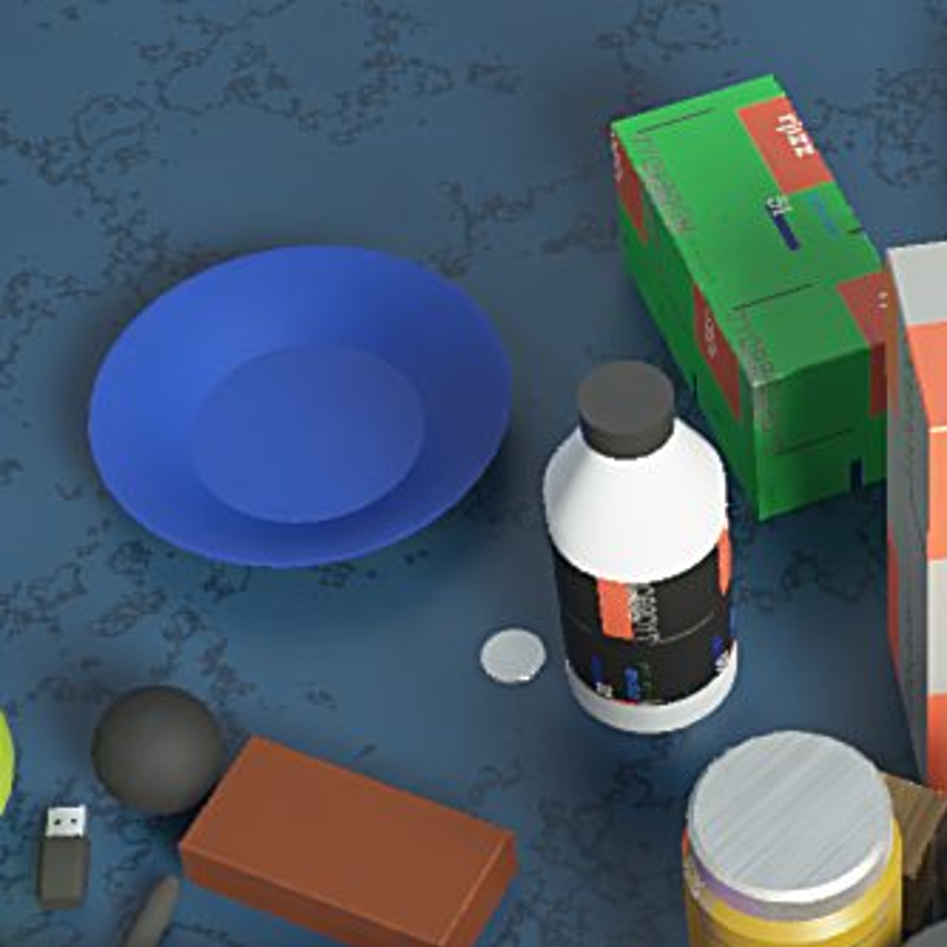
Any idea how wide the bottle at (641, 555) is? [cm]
6 centimeters
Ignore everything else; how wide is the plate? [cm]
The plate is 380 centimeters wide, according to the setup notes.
380 centimeters can't be right. It looks like about 15 centimeters.
